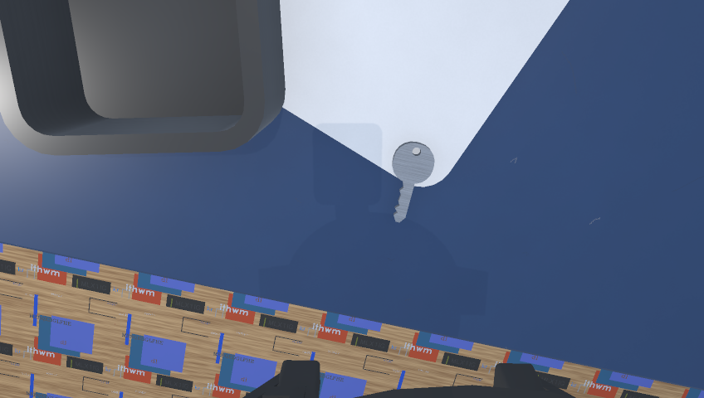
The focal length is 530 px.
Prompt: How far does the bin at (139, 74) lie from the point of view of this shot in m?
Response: 0.237 metres.

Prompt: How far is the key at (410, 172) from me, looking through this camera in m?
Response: 0.245 metres.

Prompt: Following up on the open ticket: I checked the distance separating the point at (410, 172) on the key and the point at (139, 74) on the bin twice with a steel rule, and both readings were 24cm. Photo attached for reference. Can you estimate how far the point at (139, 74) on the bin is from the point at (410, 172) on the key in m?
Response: 0.24 metres.

